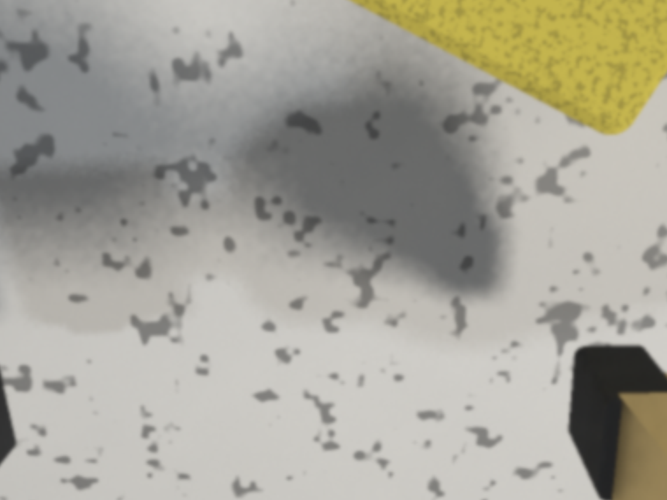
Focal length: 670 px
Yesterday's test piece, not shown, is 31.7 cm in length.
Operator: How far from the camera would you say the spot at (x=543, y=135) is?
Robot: 11.8 cm.
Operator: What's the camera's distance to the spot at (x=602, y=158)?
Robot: That's 12 cm.
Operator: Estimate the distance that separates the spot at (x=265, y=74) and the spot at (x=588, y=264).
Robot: approx 7.1 cm
